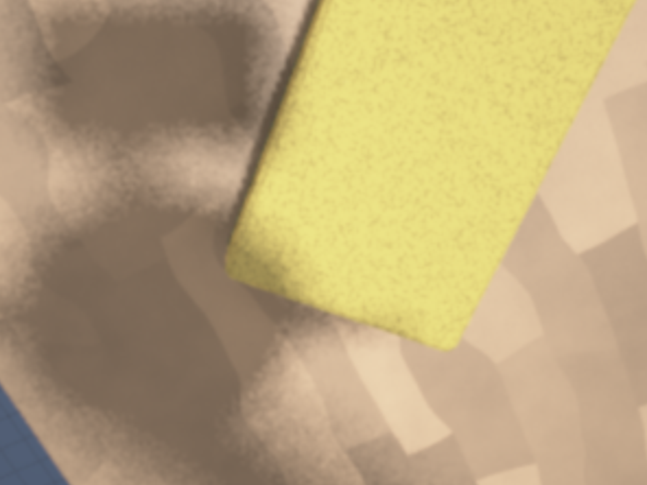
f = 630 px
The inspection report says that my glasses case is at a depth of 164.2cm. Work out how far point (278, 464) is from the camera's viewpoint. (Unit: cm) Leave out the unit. 22.7
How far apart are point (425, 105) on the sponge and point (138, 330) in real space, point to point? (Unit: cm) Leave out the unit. 11.7
